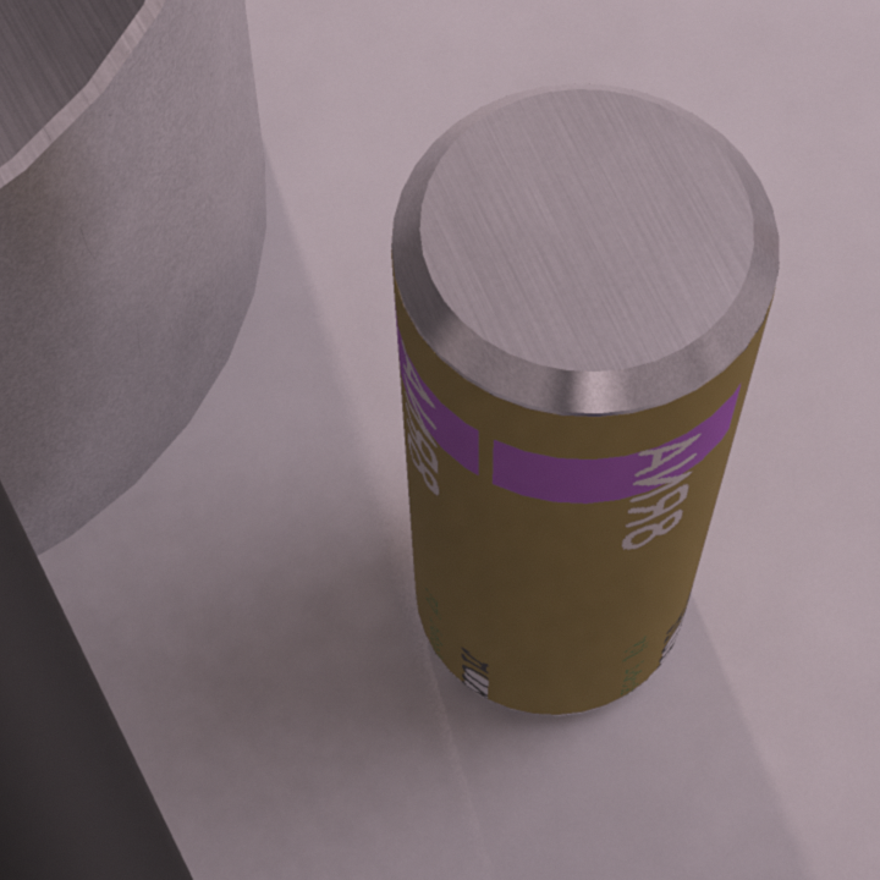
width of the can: 0.053 metres.
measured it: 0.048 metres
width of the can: 0.048 metres.
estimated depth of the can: 0.223 metres.
